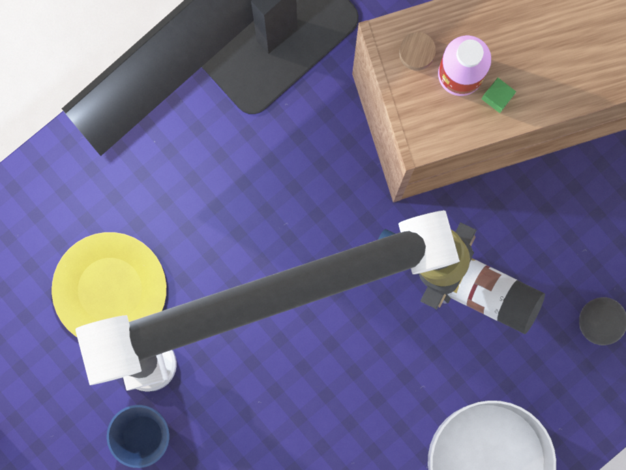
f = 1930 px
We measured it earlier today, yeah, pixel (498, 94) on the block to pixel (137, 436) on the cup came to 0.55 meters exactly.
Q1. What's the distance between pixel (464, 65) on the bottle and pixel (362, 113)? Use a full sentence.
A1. Measured point to point, pixel (464, 65) on the bottle and pixel (362, 113) are 0.38 meters apart.

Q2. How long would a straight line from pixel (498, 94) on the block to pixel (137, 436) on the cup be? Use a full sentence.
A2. Between pixel (498, 94) on the block and pixel (137, 436) on the cup, the distance is 0.55 meters.

